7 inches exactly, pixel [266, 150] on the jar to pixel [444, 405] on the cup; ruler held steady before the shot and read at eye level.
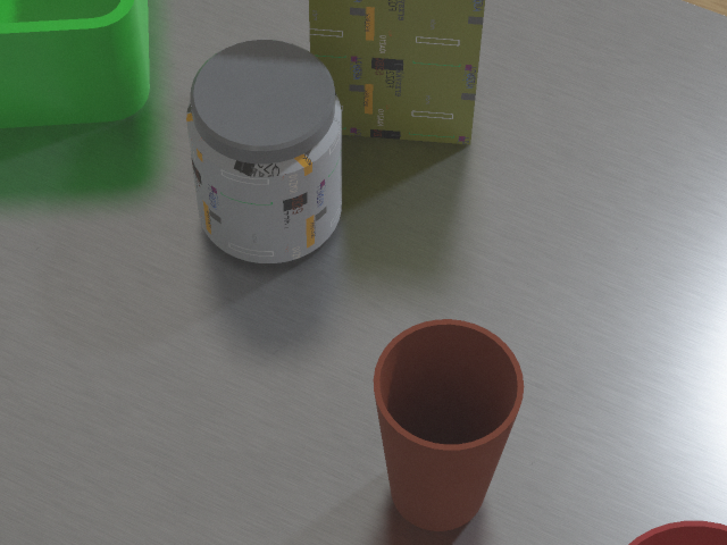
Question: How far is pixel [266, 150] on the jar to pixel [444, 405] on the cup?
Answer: 7 inches

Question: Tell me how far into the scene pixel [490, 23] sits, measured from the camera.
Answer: ~46 inches

